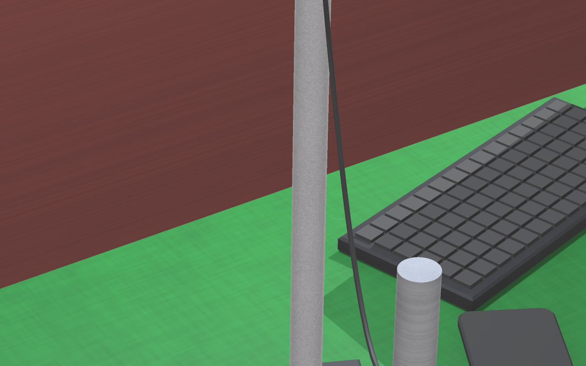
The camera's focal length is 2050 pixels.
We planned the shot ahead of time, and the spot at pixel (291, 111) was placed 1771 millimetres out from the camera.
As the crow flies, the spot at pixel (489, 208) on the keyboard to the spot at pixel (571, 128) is 155 millimetres.
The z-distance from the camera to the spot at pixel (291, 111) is 1771 millimetres.
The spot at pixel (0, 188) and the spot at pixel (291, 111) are 281 millimetres apart.
